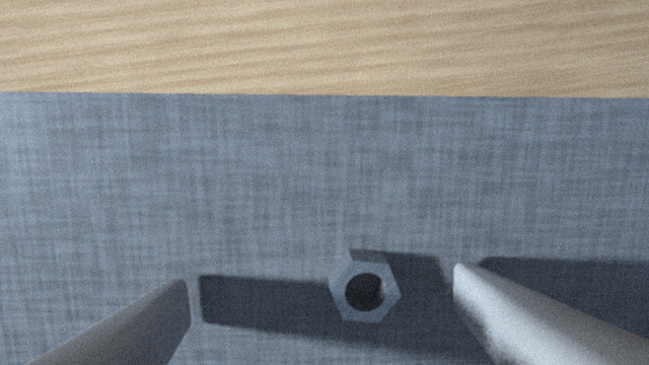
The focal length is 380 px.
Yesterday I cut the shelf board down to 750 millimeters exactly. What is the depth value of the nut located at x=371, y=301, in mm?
122 millimeters
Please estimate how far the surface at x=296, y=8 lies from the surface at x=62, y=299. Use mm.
116 millimeters
